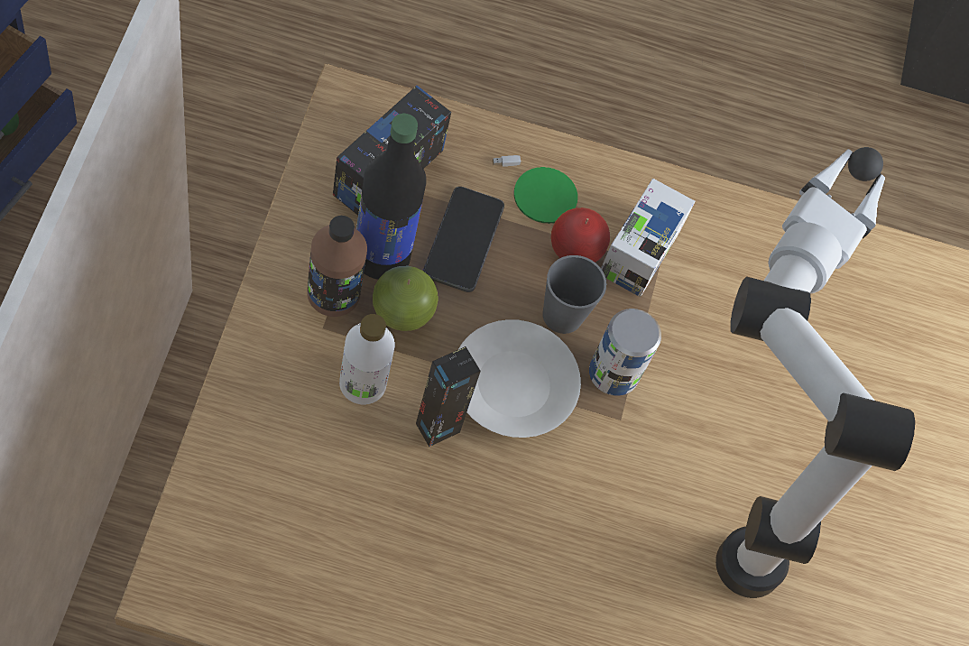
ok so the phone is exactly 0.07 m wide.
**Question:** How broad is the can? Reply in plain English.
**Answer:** The true width of the can is 0.06 m.

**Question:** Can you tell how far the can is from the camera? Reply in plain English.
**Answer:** The can has a depth from the camera of 1.84 m.

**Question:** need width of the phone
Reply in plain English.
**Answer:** In reality, the phone is 0.07 m wide.

